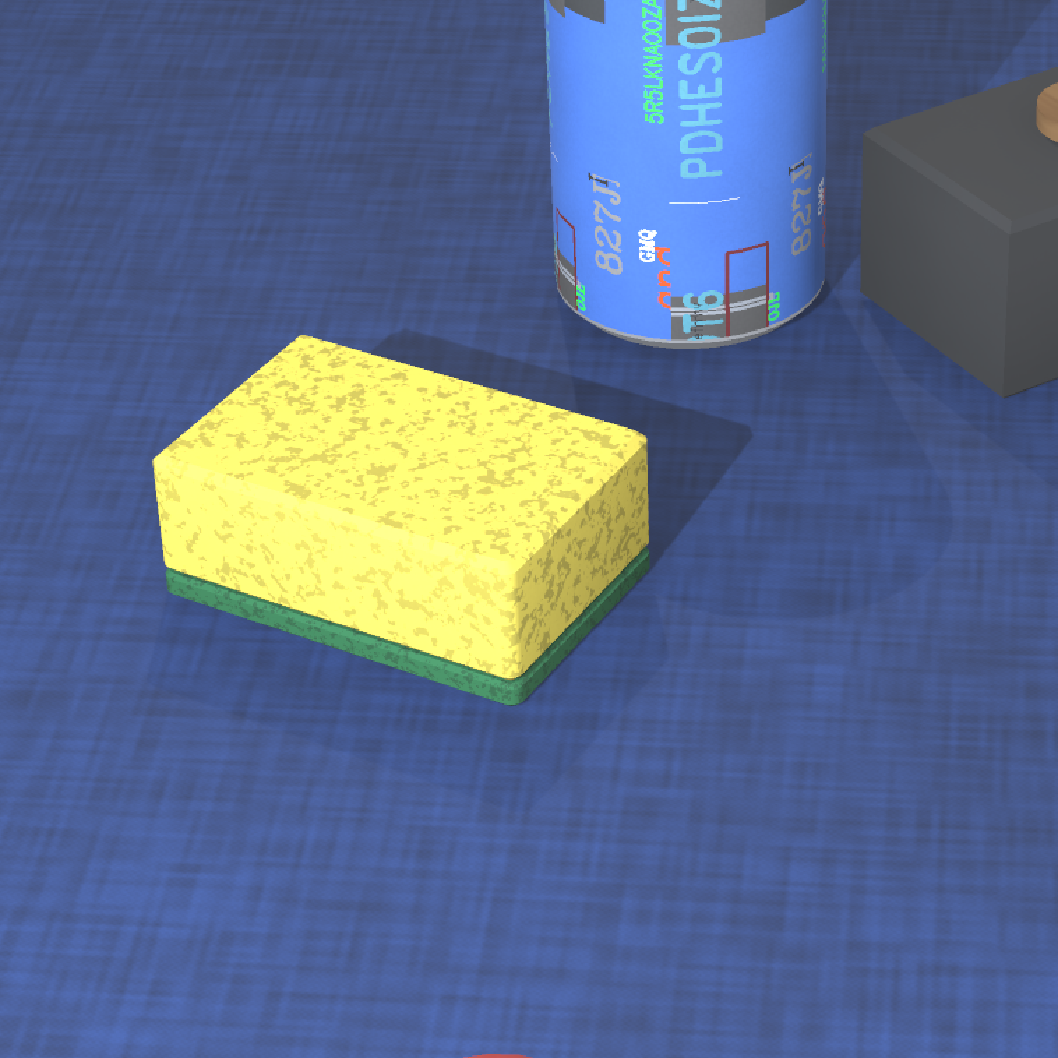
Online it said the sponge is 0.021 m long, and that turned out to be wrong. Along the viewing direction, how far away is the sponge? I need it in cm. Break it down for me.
Actual size ≈ 10.5 cm
Edges: (163, 449), (633, 585)
Size in the image = √((633 - 163)² + (585 - 449)²) = 489 px
Focal length ≈ 3640 px
Depth = focal length · actual size / size in the image = 3640 · 10.5 / 489 = 78.2 cm
